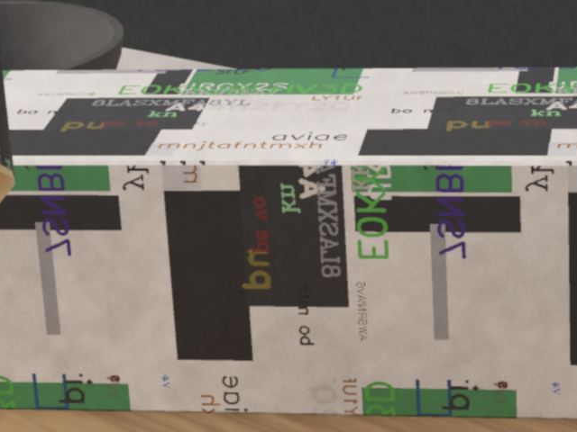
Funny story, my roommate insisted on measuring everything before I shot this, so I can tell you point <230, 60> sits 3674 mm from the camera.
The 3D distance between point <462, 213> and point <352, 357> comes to 57 mm.
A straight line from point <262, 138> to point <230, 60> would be 3015 mm long.
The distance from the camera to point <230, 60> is 3674 mm.
